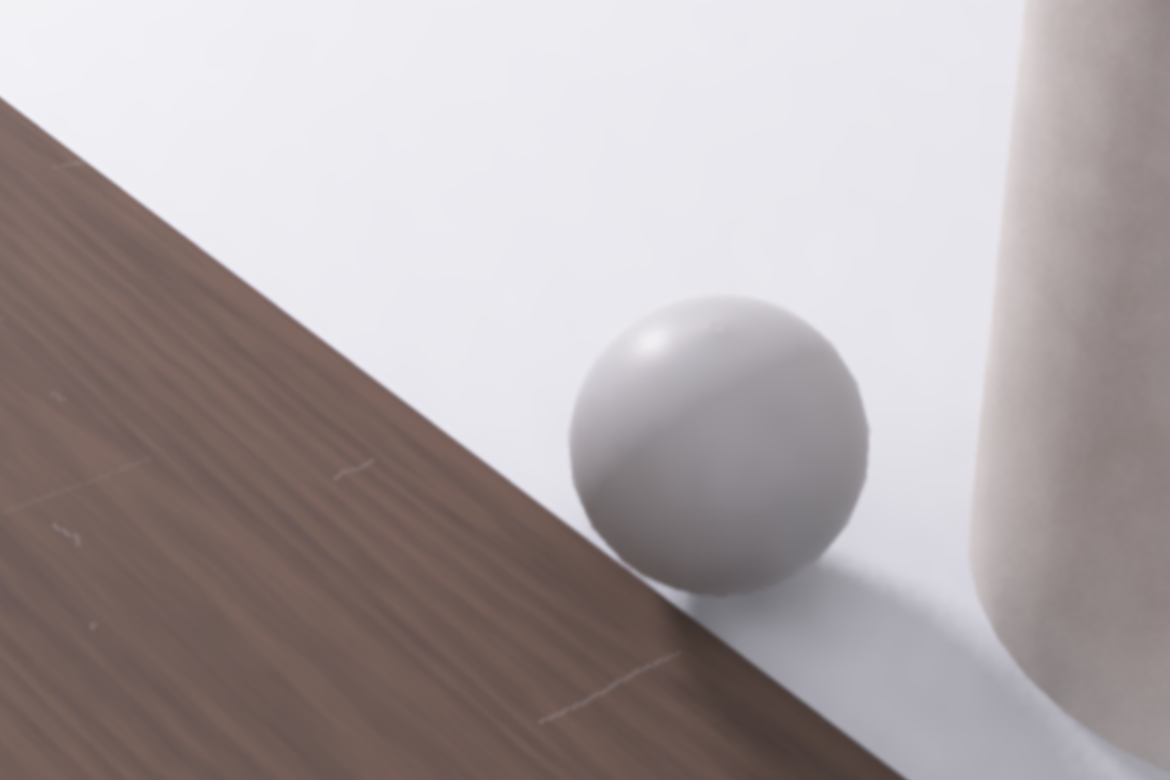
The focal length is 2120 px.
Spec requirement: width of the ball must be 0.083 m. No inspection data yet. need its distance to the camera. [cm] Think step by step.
Real size ≈ 3.9 cm
Edges: (612, 550), (826, 336)
Size in pixels = √((826 − 612)² + (550 − 336)²) = 303 px
Depth = focal length × real size / size in pixels = 2120 × 3.9 / 303 = 27.3 cm
